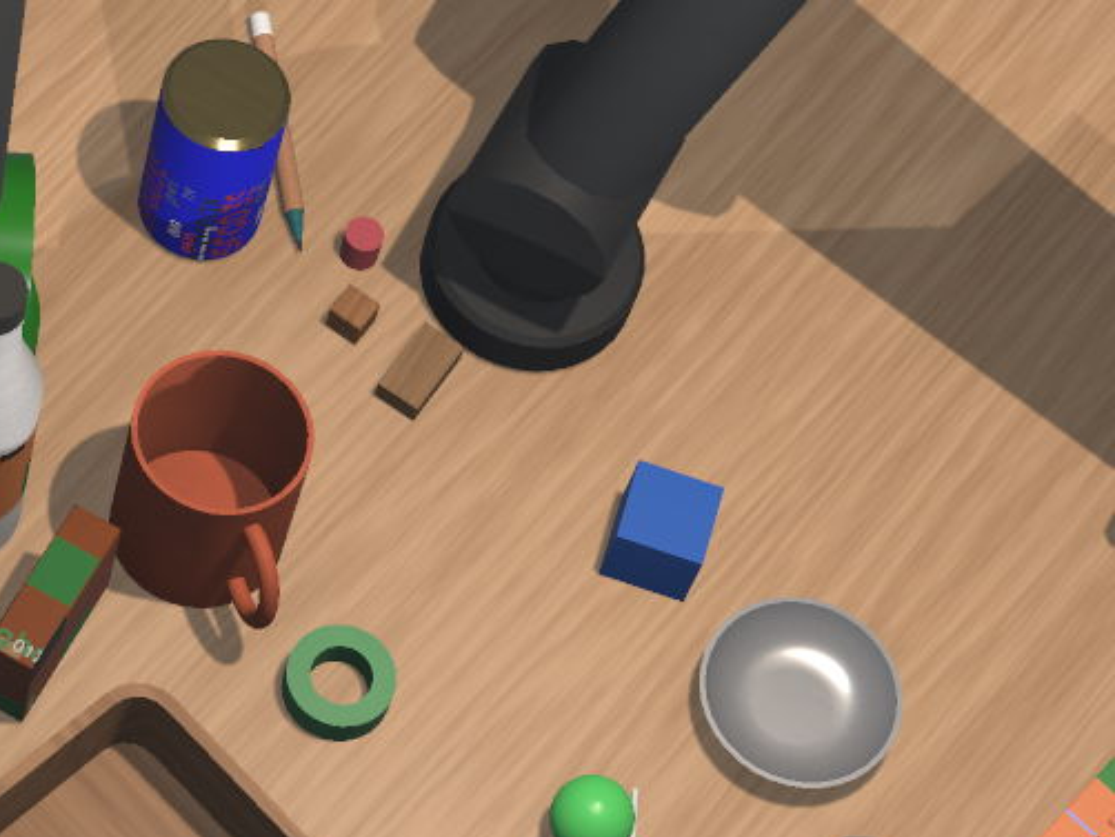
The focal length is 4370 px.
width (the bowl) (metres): 0.1
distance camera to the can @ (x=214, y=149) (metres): 2.2
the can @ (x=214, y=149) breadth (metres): 0.06
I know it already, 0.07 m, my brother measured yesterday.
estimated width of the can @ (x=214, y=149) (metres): 0.07
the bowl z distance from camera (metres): 2.44
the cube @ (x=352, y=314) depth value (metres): 2.48
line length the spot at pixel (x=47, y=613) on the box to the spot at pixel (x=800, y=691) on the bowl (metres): 0.43
